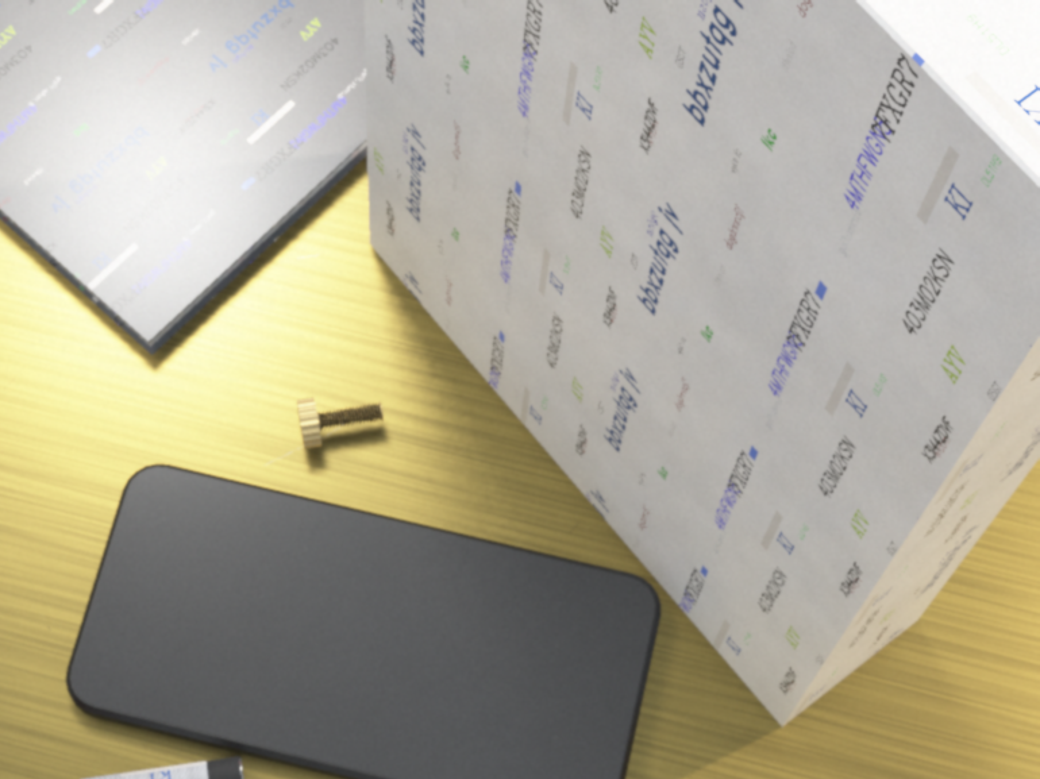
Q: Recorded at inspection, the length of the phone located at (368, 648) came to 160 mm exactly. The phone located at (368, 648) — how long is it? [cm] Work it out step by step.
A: Actual size = 16.0 cm, as given
So the length is 16.0 cm.
